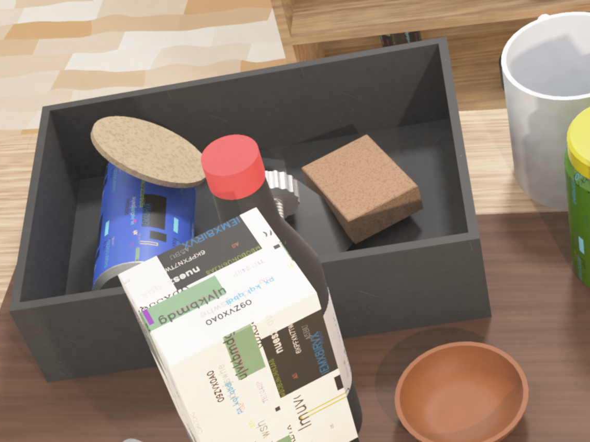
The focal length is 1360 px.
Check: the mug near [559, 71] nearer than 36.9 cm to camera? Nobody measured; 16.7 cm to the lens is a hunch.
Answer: no
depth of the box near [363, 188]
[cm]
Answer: 93.4
